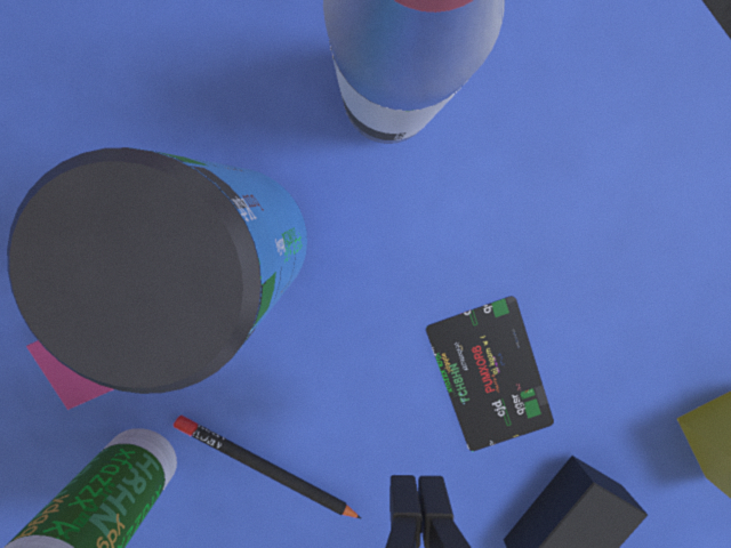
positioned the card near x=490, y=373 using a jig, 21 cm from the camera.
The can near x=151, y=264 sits 10.1 cm from the camera.
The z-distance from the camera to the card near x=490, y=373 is 21 cm.
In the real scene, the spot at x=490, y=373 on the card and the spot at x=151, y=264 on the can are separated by 16.8 cm, point to point.
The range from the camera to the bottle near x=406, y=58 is 8.3 cm.
